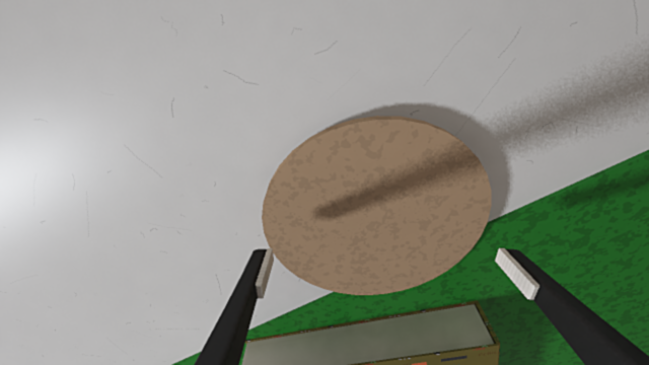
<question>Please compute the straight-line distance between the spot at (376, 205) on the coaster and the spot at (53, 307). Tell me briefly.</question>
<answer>About 8.5 inches apart.</answer>
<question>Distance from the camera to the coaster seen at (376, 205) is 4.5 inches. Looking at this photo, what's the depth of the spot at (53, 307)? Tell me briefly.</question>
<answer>6.6 inches from the camera.</answer>
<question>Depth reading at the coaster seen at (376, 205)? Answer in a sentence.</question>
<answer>It's 4.5 inches, as stated.</answer>
